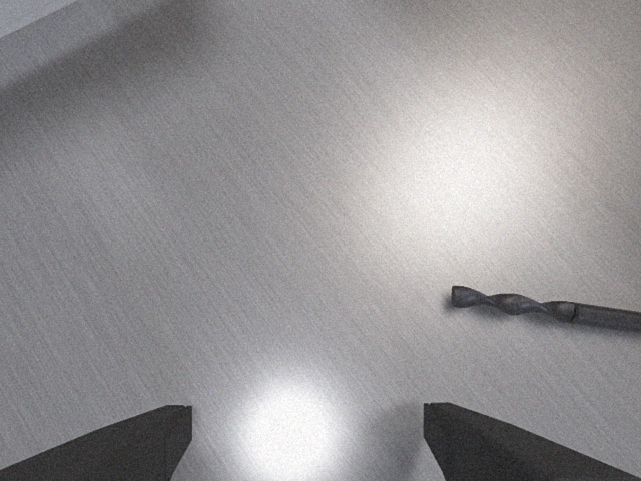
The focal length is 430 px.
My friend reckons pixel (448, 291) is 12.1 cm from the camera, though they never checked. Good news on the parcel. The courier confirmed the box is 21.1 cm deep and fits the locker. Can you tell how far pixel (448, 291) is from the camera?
approx. 14.7 cm

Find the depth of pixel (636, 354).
approx. 14.8 cm

